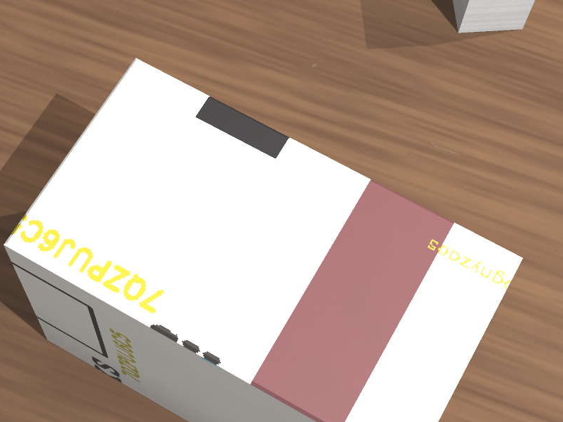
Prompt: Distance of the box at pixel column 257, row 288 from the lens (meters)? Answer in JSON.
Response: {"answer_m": 0.297}

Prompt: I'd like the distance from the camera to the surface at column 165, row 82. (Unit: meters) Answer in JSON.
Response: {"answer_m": 0.318}

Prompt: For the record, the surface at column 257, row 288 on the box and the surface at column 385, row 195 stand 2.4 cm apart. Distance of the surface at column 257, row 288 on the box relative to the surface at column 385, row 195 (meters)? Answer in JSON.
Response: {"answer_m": 0.024}

